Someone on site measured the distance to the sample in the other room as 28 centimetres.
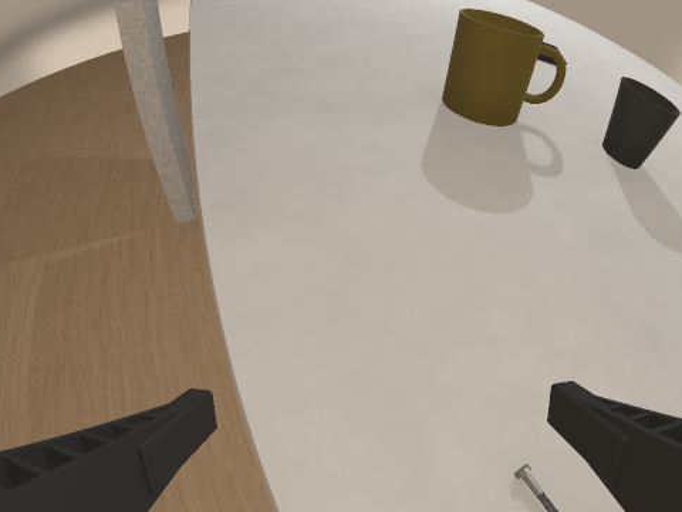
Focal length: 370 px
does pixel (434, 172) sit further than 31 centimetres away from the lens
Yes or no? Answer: No.
